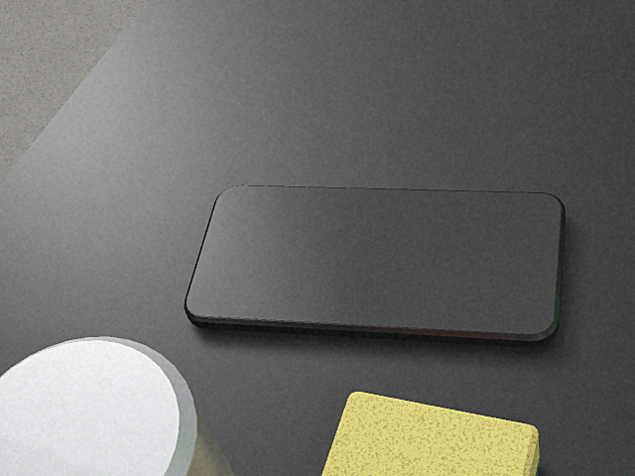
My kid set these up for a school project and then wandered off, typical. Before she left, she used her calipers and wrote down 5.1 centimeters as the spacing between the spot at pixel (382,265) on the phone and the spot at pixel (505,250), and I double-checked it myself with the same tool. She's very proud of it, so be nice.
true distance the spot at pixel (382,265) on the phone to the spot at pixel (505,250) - 5.1 centimeters
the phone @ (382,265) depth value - 46.3 centimeters
